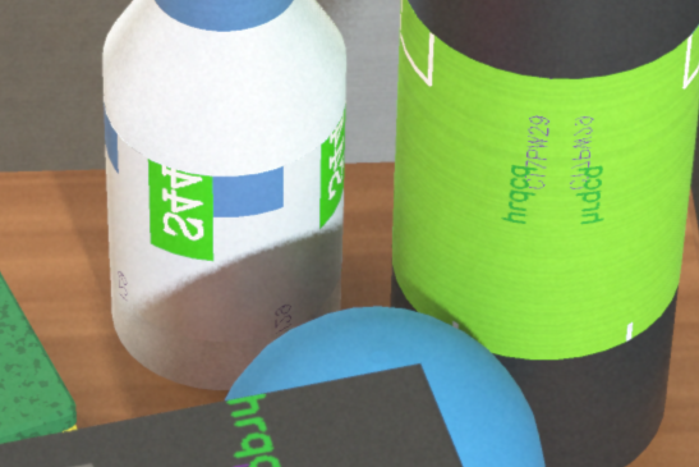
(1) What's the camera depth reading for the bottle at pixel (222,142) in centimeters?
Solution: About 72.9 centimetres.
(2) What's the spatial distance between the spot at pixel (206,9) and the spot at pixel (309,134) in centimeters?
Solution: About 3.7 centimetres.
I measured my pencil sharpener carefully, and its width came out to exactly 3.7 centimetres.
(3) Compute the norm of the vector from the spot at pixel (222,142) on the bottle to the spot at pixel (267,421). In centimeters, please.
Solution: About 35.2 centimetres.
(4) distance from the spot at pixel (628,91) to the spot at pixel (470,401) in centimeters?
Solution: About 6.6 centimetres.
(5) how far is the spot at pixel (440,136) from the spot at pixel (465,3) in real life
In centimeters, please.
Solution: About 3.7 centimetres.
